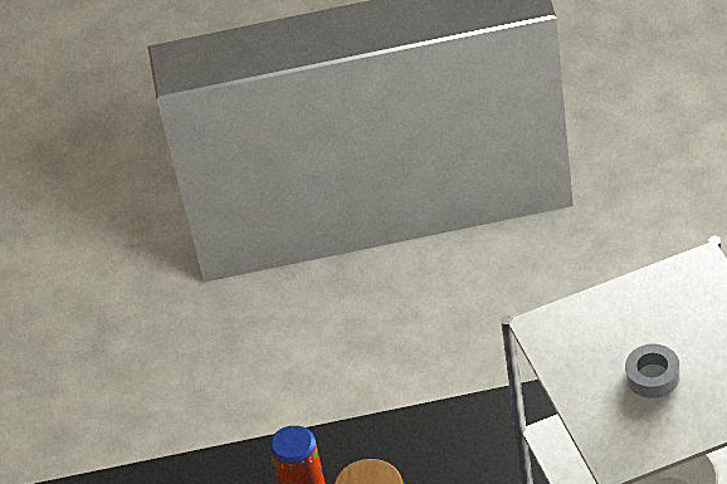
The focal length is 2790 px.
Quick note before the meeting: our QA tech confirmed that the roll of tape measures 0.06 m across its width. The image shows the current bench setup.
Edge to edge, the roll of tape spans 0.06 m.
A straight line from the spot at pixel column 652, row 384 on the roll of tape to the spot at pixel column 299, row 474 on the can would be 0.58 m long.
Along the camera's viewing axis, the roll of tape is 3.1 m out.
